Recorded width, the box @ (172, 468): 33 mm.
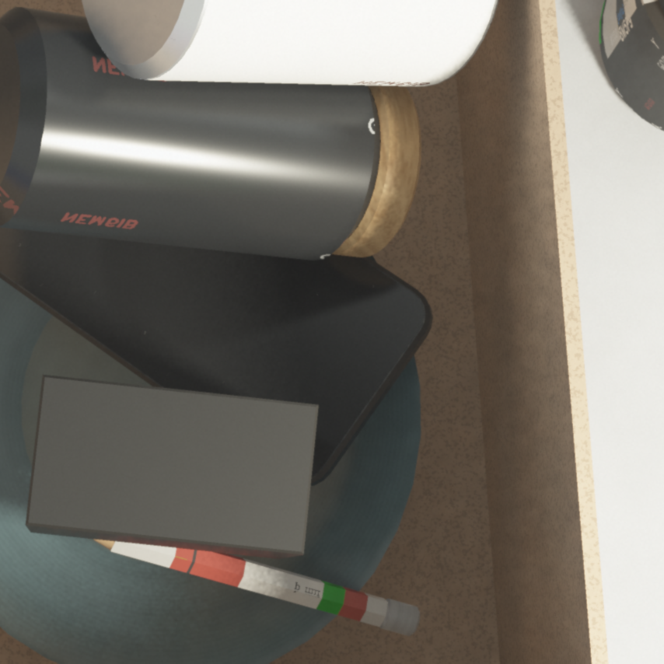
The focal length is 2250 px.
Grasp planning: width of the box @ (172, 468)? According to the information above, 33 mm.
